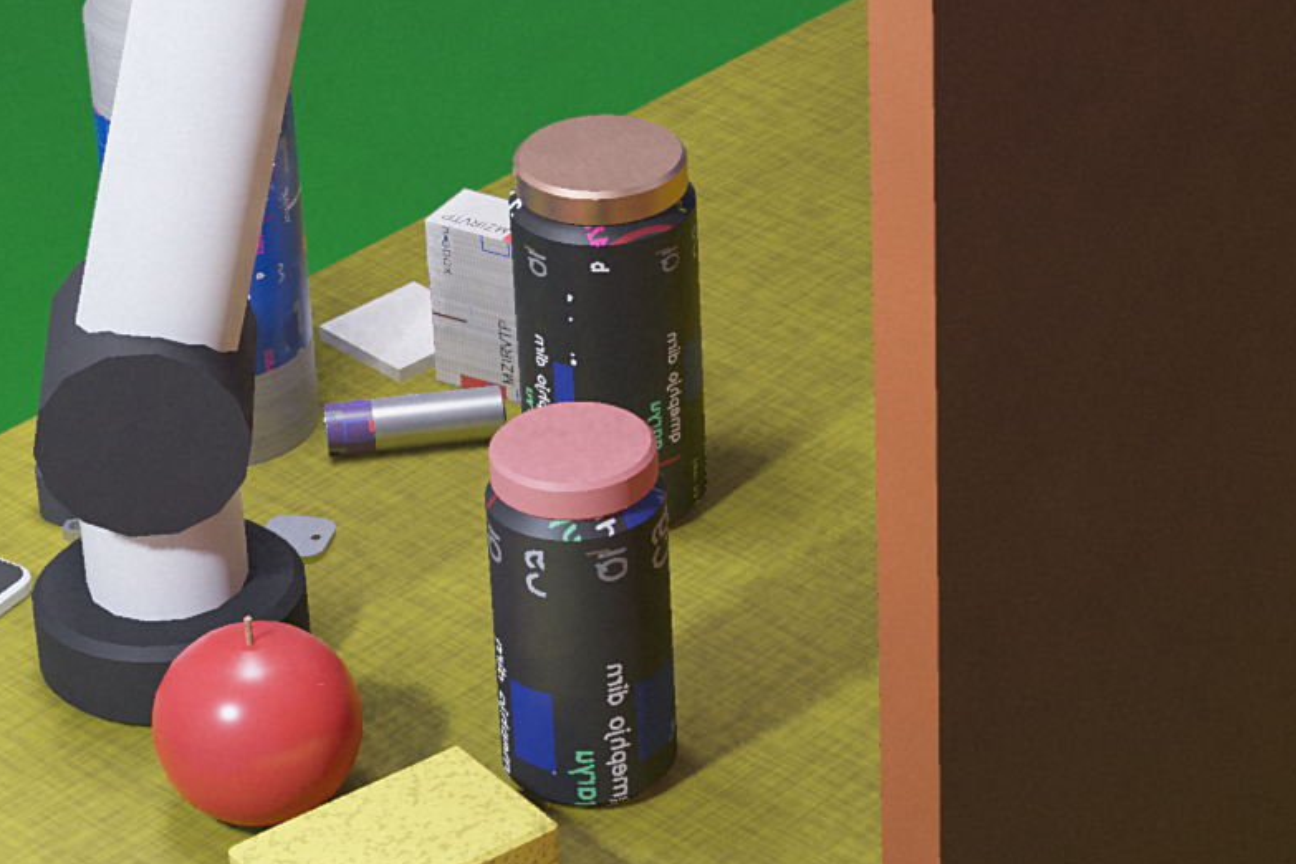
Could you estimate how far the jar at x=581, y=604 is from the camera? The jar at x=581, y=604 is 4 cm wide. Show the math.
Real size ≈ 4.0 cm (given)
Edge pixels: (491, 608), (671, 600)
Size in the image = √((671 − 491)² + (608 − 600)²) = 180 px
Focal length ≈ 4640 px
Depth = focal length × real size / size in the image = 4640 × 4.0 / 180 = 103.1 cm
